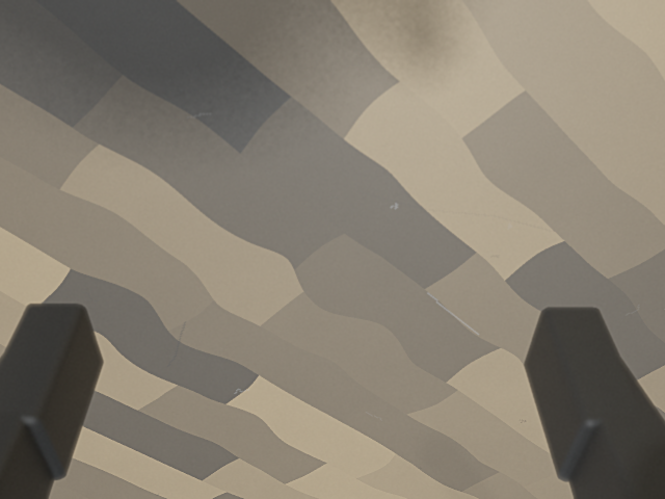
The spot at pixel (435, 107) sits 0.163m from the camera.
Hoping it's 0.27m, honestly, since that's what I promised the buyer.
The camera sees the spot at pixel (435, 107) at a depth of 0.163m.
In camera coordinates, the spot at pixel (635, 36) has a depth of 0.153m.
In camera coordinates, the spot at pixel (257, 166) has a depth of 0.173m.
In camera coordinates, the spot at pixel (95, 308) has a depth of 0.205m.
